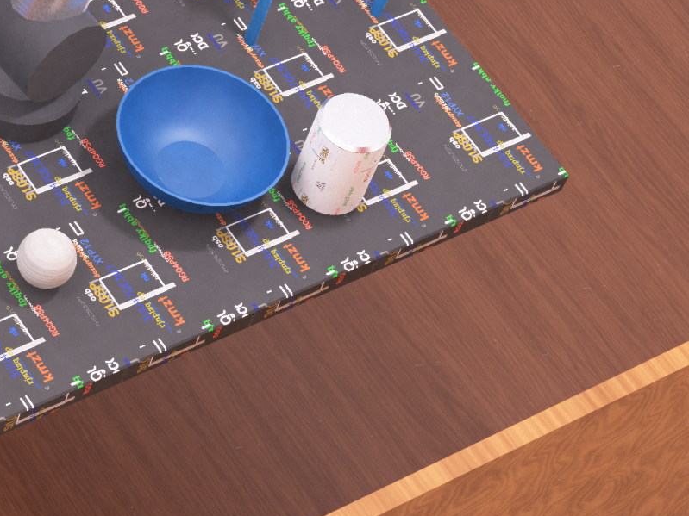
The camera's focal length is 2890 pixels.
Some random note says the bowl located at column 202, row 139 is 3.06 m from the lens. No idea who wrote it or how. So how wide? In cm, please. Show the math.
Distance ≈ 283.4 cm
Opposite edges: (118, 139), (288, 139)
Span in the image = 288 − 118 = 170 px
Physical span = distance × span in the image ÷ focal length = 283.4 × 170 ÷ 2890 = 16.7 cm
